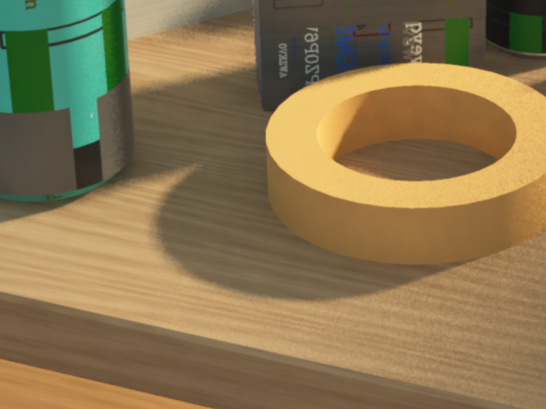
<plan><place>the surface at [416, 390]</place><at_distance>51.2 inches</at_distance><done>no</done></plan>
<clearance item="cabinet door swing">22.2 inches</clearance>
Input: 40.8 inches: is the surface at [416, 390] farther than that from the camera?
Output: No.
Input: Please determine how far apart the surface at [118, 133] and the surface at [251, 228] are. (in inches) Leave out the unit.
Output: 2.6
